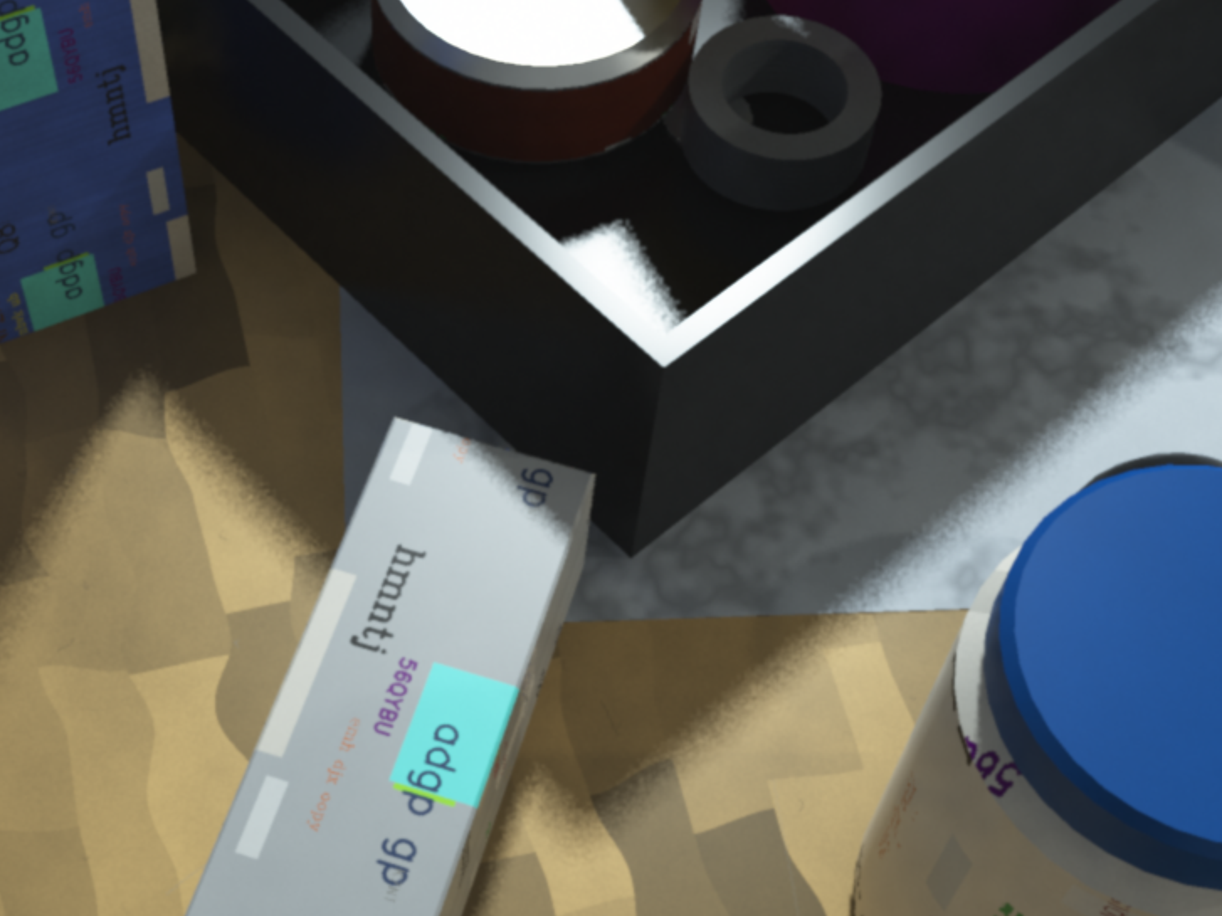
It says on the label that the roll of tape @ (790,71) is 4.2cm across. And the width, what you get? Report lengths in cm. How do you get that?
Physical span = 4.2 cm (as stated)
So the width is 4.2 cm.
